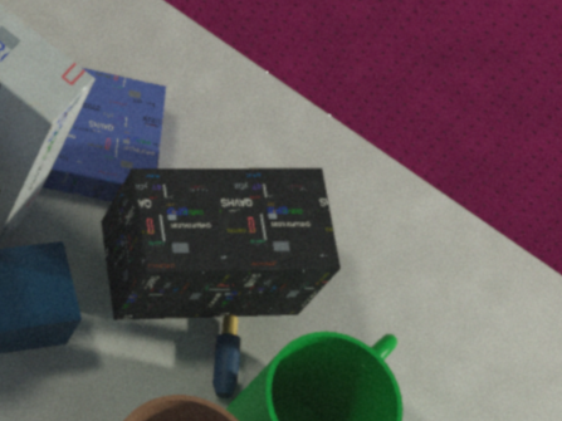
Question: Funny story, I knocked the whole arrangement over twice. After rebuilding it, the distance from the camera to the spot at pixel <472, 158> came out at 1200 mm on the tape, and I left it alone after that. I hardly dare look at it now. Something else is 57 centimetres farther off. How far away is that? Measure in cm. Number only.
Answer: 177

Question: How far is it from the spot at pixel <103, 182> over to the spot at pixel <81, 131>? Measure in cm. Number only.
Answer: 2.9

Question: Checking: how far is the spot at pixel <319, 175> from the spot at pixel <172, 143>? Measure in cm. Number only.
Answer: 9.5

